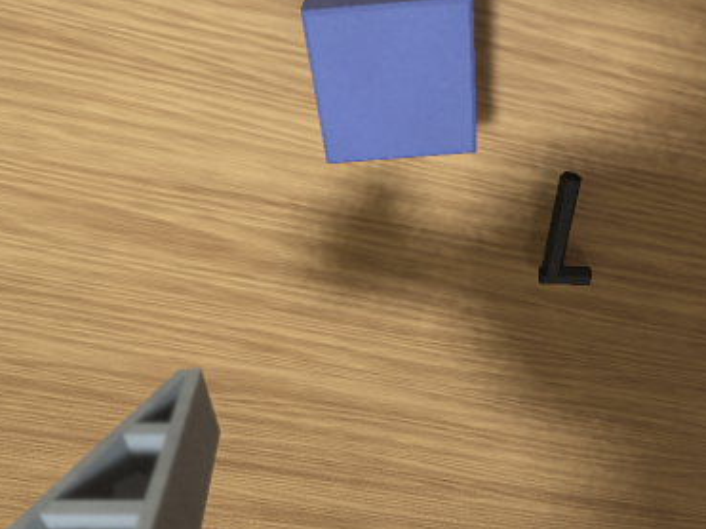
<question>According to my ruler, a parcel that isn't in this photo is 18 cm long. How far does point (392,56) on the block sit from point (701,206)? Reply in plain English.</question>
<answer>The distance from point (392,56) on the block to point (701,206) is 12.8 cm.</answer>
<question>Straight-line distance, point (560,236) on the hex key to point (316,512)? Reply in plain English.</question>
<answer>The distance from point (560,236) on the hex key to point (316,512) is 19 cm.</answer>
